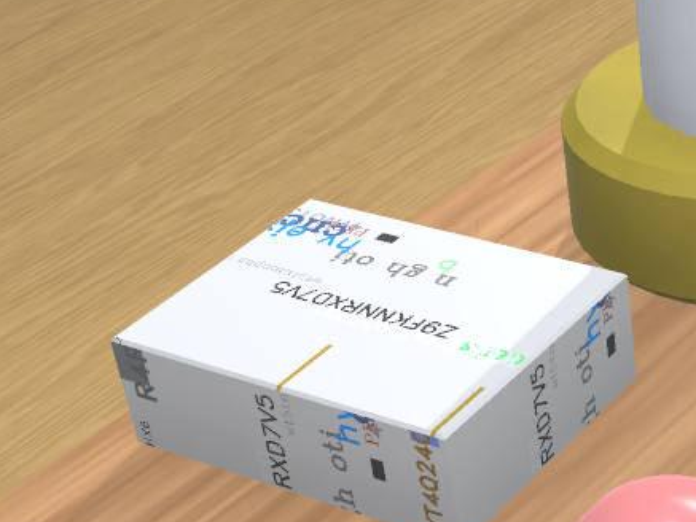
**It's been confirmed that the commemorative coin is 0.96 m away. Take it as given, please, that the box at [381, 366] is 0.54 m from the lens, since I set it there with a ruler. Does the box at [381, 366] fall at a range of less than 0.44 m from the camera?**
no

